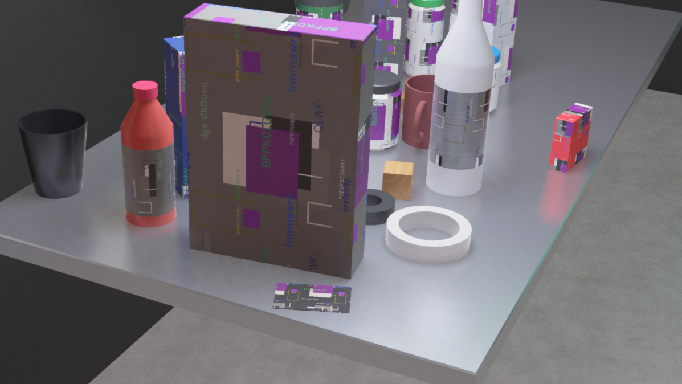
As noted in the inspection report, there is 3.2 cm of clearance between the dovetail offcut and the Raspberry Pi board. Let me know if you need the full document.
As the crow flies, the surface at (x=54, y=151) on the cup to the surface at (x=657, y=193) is 222.2 cm.
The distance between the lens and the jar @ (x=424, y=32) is 180.4 cm.
